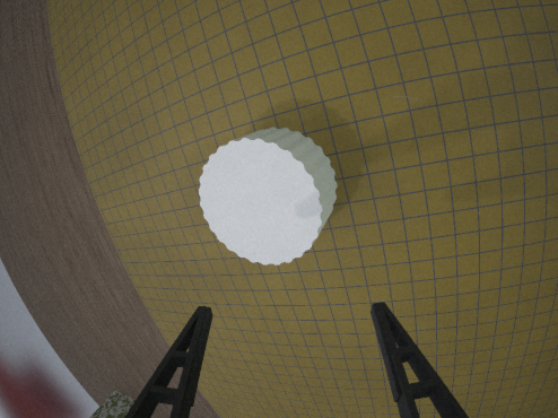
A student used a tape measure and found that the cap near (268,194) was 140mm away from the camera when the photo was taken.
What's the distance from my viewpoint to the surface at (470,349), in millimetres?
167mm
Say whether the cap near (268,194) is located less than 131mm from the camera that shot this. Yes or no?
no
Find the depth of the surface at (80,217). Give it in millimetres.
1610mm
